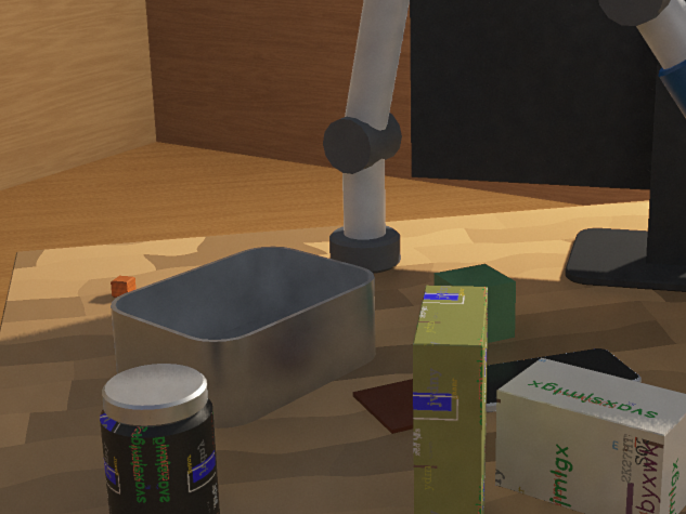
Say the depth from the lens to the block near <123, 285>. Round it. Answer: 49 inches.
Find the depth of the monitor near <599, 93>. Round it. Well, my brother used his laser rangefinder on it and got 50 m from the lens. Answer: It looks closer to 50 inches, so I'd double-check that 50 m.
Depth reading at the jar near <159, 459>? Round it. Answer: 30 inches.
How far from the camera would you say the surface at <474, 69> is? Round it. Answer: 51 inches.
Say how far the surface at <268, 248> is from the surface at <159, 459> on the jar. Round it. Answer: 16 inches.
